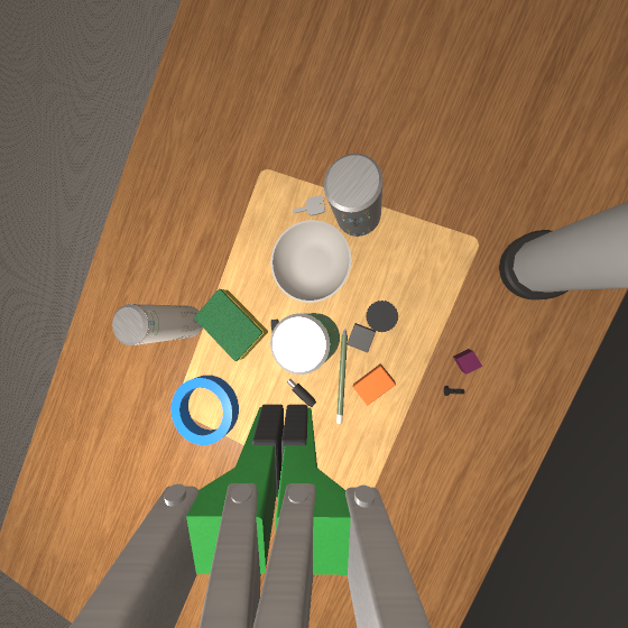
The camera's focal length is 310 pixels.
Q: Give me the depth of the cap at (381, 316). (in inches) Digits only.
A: 17.1
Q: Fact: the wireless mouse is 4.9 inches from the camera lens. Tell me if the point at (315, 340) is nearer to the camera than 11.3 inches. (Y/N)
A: N
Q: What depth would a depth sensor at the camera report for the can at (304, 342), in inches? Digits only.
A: 14.5
